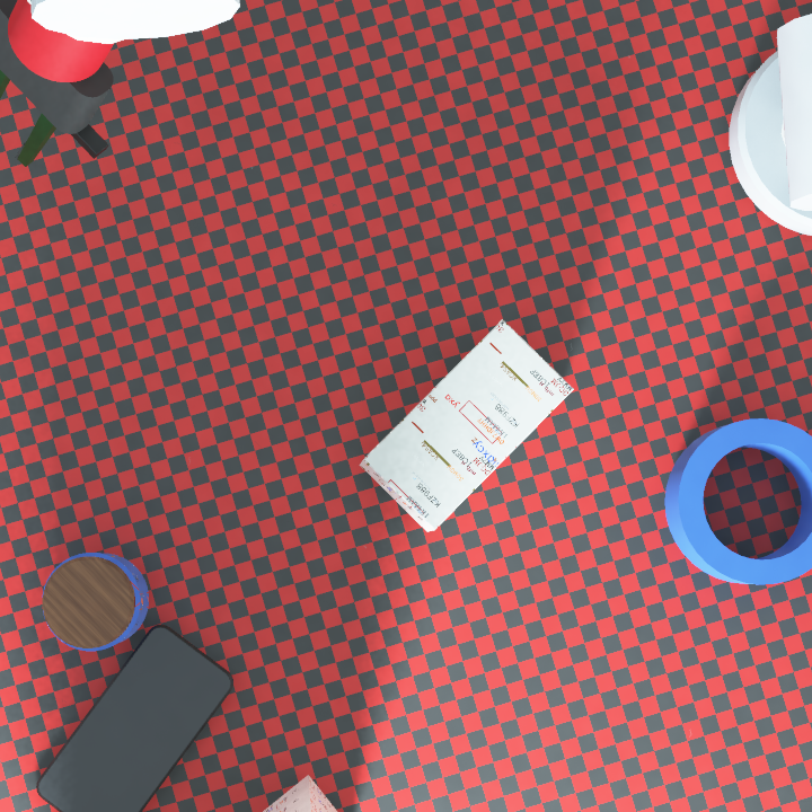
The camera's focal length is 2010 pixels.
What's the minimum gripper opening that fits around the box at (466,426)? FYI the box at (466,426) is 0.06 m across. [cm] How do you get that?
Actual size = 6.0 cm (as stated)
Answer: 6.0 cm
